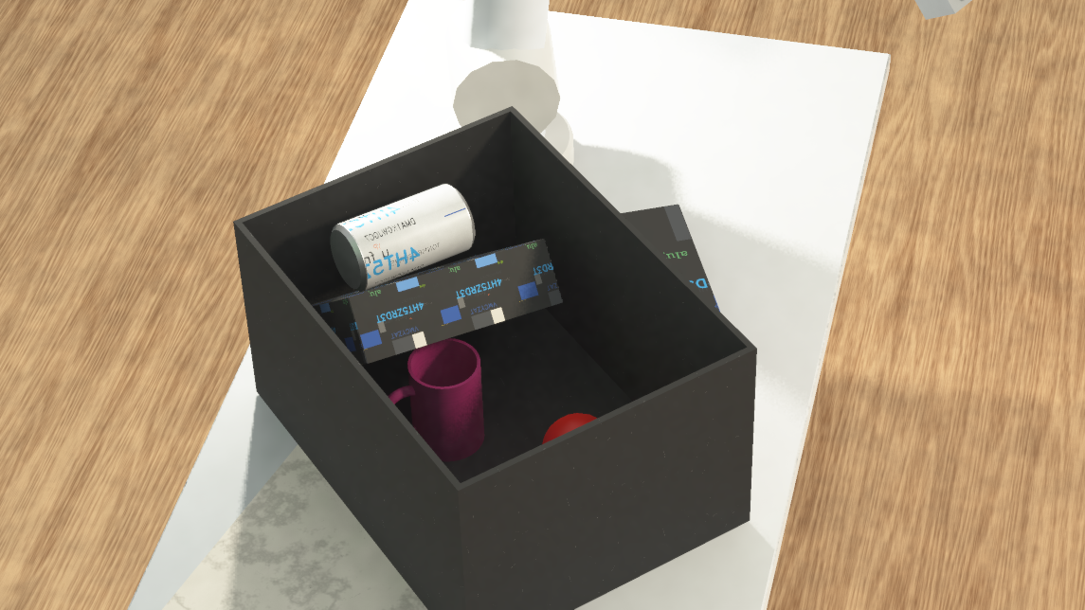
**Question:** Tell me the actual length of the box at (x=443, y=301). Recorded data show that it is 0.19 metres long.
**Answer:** 0.19 metres

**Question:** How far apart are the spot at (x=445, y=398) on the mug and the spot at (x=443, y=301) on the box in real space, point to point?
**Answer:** 0.08 metres

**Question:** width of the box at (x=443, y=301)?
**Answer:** 0.06 metres

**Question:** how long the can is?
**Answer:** 0.12 metres

